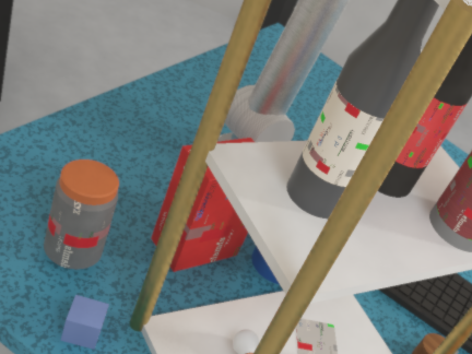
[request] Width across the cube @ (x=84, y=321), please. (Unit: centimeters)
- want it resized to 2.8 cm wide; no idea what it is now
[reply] 3.5
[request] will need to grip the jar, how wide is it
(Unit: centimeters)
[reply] 6.3
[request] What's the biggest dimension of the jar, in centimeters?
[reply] 13
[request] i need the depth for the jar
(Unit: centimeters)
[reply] 77
